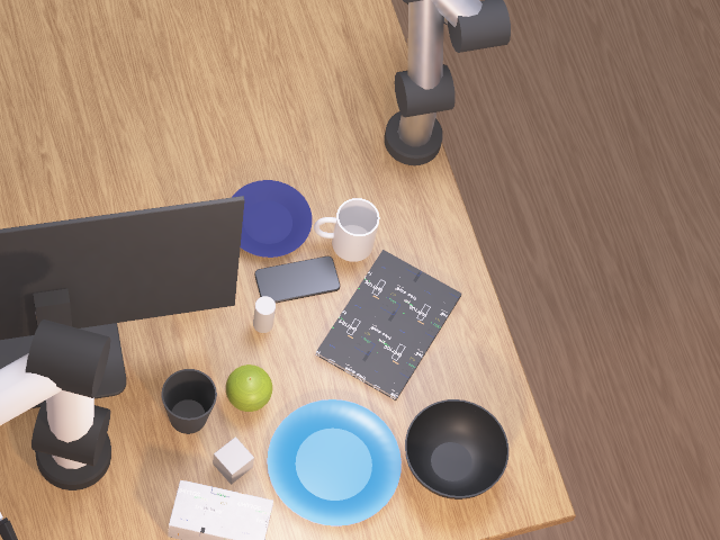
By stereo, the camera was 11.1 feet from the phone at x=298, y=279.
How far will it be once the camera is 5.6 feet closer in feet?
5.5 feet

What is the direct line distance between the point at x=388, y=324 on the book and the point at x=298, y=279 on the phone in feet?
about 0.6 feet

